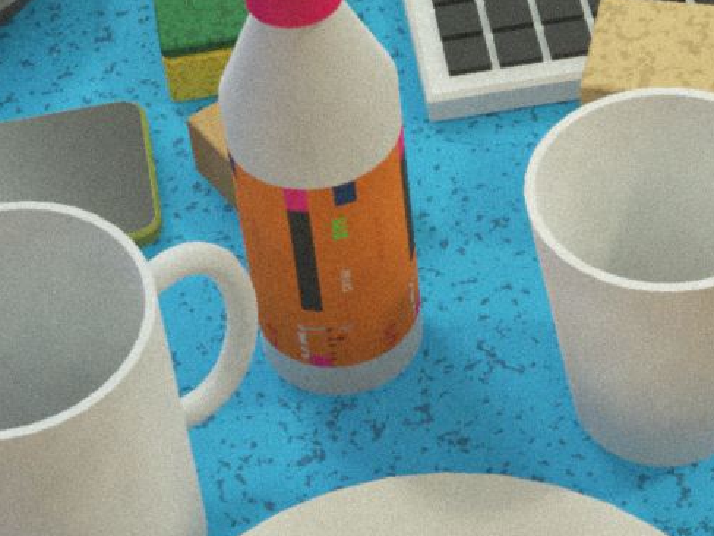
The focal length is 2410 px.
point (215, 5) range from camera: 904 mm
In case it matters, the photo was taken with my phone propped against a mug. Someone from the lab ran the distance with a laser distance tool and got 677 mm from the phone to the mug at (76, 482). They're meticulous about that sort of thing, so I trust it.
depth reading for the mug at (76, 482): 677 mm
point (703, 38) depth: 792 mm
